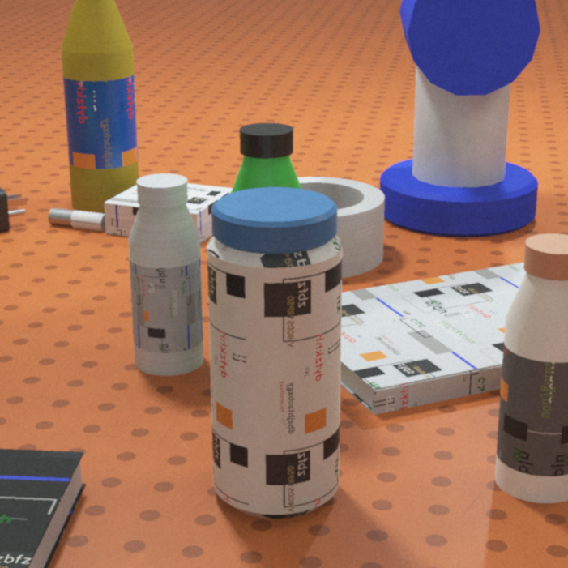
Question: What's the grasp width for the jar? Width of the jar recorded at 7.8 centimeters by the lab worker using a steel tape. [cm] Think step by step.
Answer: Real size = 7.8 cm, as given
Answer: 7.8 cm
